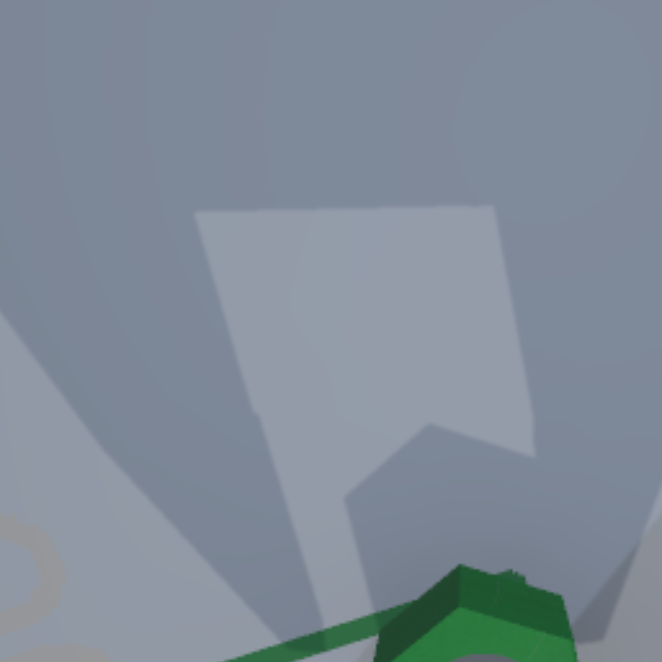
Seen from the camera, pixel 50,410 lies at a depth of 11 centimetres.
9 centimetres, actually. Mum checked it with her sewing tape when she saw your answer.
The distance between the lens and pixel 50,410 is 9 centimetres.
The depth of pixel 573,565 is 8 centimetres.
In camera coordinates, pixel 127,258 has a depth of 9 centimetres.
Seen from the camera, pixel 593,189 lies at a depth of 8 centimetres.
